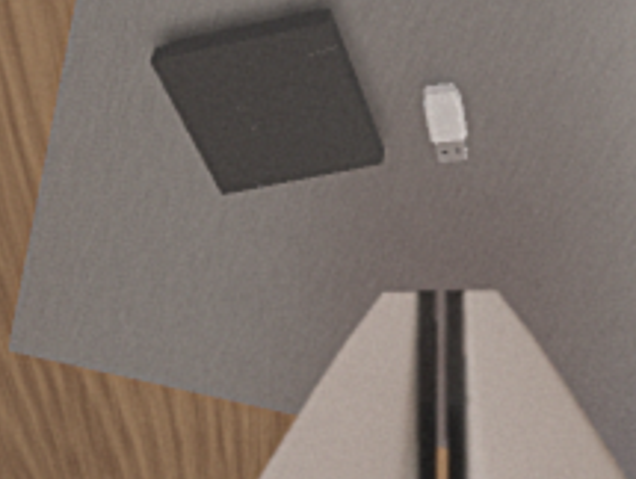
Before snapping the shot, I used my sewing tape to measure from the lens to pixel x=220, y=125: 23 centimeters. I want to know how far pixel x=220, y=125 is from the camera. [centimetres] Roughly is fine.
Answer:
23 centimeters
